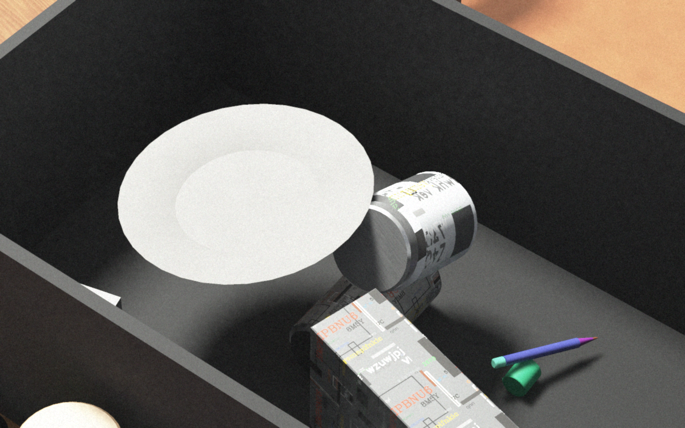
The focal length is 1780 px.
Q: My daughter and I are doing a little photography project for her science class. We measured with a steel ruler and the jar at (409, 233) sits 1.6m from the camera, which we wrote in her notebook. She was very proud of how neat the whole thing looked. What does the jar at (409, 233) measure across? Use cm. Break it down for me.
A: Depth ≈ 160.0 cm, as given
Edge pixels: (381, 190), (427, 275)
Size in pixels = √((427 - 381)² + (275 - 190)²) = 97 px
True size = depth · size in pixels / focal length = 160.0 · 97 / 1780 = 8.7 cm
